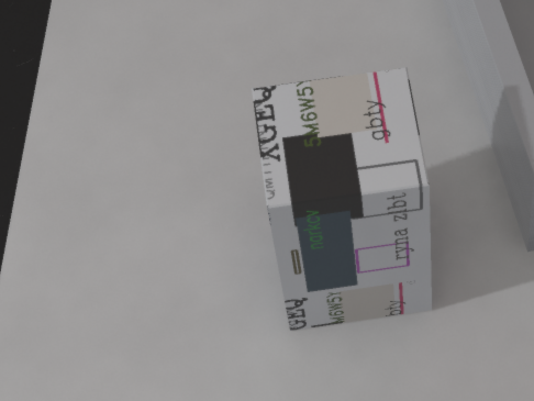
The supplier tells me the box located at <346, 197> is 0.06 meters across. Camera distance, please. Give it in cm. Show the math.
Physical size = 6.0 cm (from the question)
Opposite edges: (267, 210), (429, 186)
Size in pixels = sqrt((429 - 267)**2 + (210 - 186)**2) = 164 px
Focal length ~ 1610 px
Depth = focal length * physical size / size in pixels = 1610 * 6.0 / 164 = 58.9 cm
